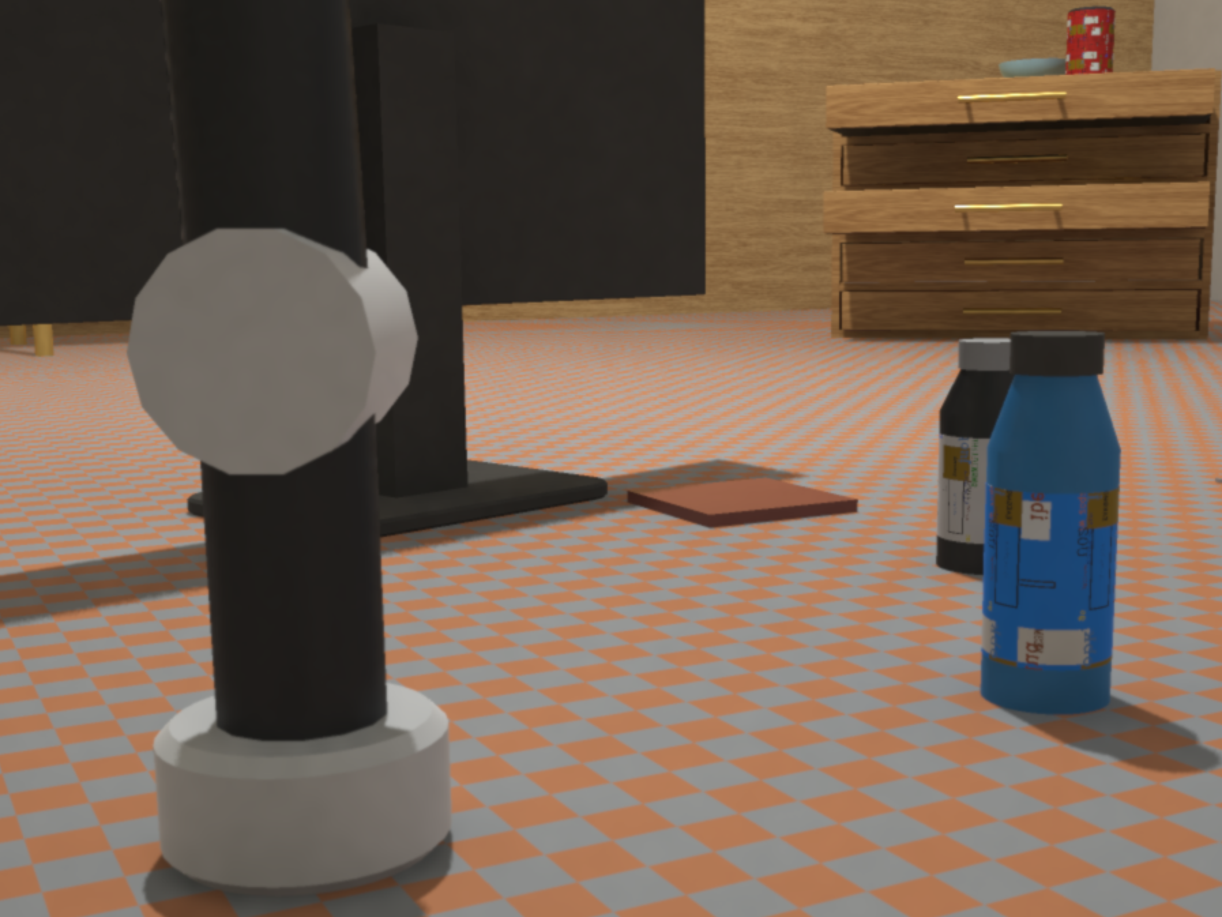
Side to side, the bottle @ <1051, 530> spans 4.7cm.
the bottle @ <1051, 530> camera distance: 54.7cm
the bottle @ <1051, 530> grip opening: 4.7cm
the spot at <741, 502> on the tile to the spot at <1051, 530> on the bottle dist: 44.6cm
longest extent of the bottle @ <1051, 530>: 14cm
